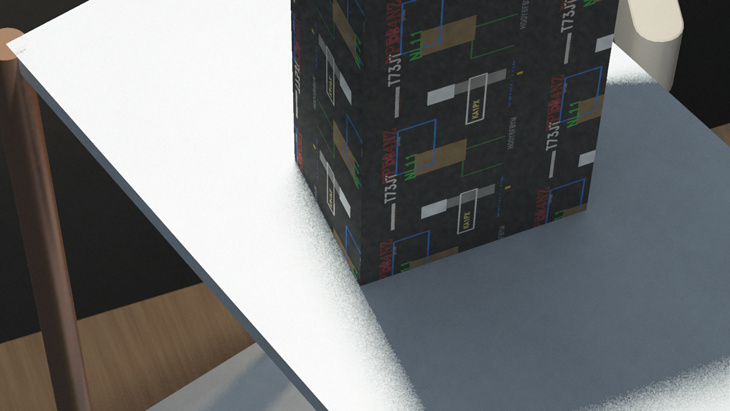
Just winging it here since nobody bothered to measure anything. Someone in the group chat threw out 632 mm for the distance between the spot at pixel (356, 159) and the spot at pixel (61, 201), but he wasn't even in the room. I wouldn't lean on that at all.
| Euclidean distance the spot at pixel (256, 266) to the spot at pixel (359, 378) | 58 mm |
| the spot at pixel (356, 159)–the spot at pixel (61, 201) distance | 822 mm |
